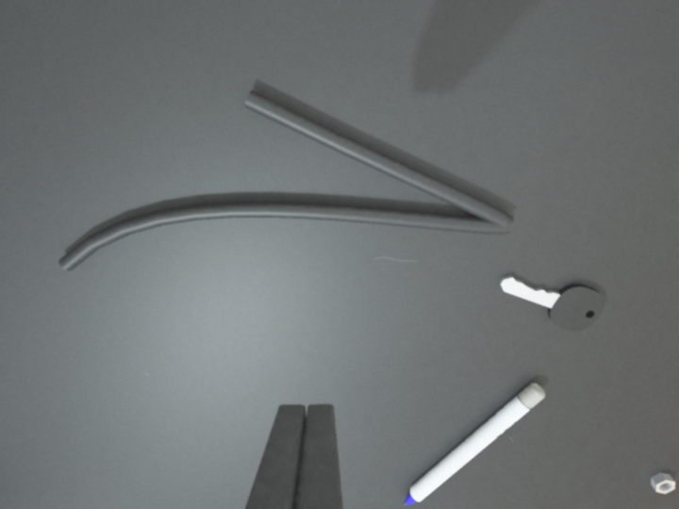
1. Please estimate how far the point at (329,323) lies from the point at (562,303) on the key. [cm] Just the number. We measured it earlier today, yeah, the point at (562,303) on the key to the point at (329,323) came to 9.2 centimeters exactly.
9.2
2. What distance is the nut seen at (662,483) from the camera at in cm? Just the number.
21.5
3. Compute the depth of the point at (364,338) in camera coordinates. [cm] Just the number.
18.9
